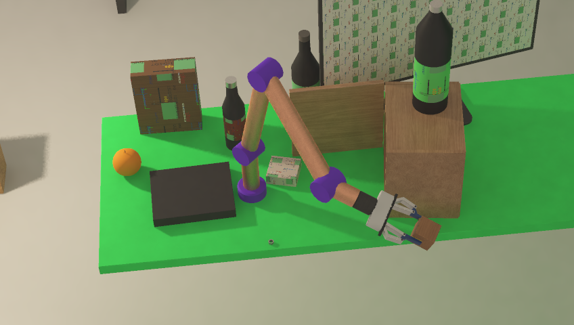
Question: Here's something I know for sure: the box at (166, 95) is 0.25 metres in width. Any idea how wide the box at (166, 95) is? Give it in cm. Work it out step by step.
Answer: Actual size ~ 25.0 cm (from the question)
There's nothing to calculate: the width is 25.0 cm.
